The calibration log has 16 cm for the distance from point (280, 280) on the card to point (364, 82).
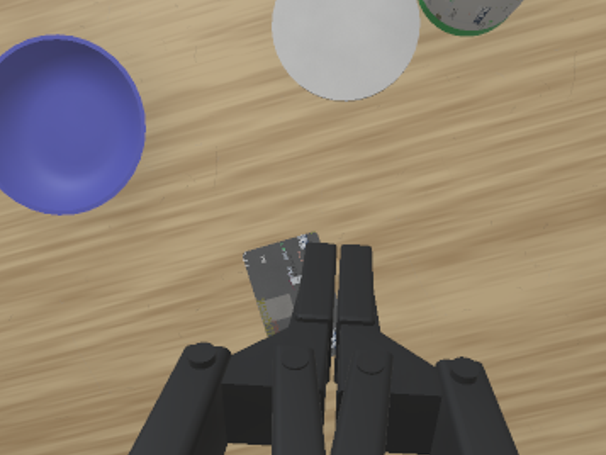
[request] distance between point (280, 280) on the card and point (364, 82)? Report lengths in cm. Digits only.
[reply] 16
